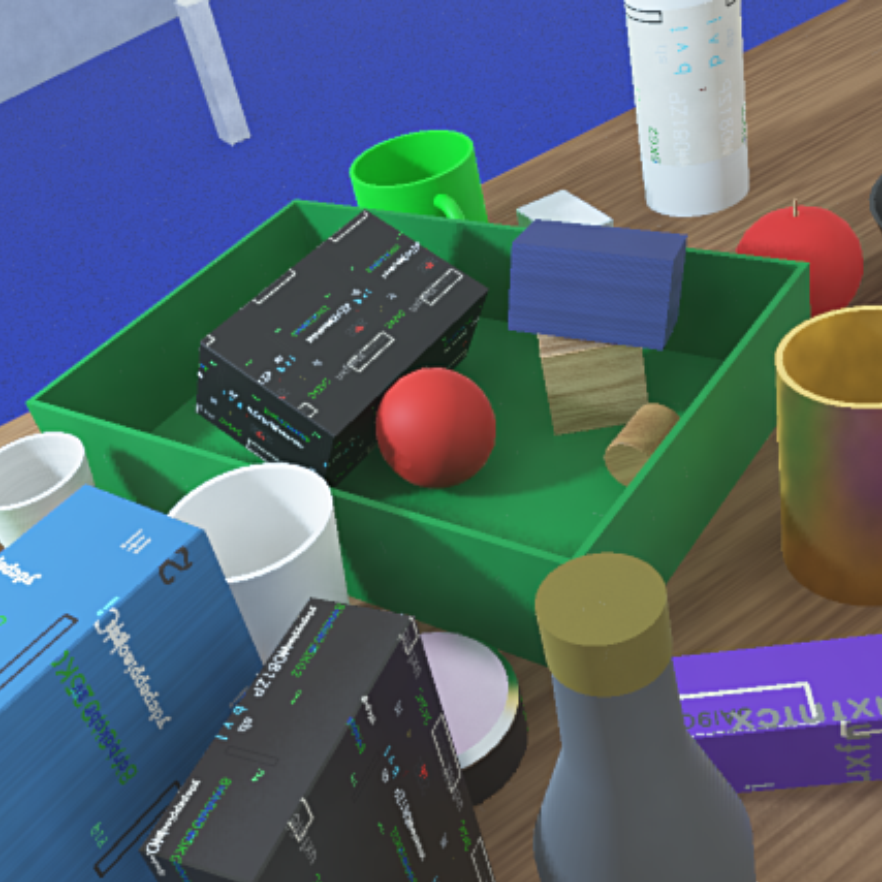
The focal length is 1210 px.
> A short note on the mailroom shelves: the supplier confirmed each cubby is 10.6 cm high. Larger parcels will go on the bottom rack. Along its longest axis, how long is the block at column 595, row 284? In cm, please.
It's 9.1cm long.
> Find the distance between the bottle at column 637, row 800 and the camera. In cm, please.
Maybe 29.6cm.
